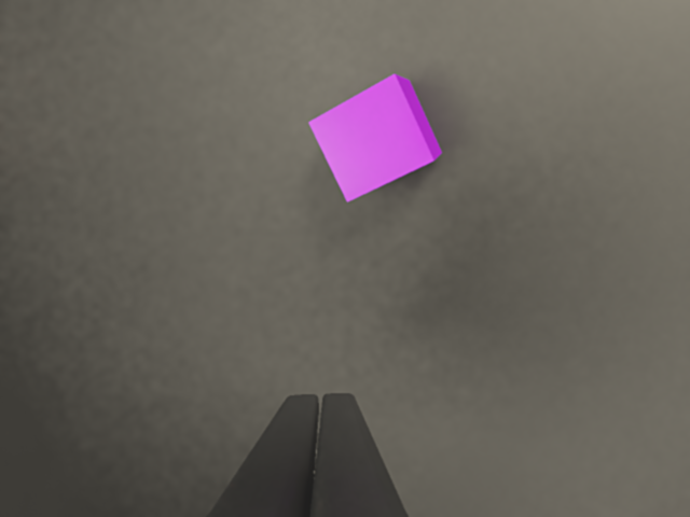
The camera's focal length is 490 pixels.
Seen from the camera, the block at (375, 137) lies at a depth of 9 centimetres.
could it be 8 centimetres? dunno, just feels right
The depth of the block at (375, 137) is 9 centimetres.
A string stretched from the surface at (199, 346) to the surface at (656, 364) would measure 12 centimetres.
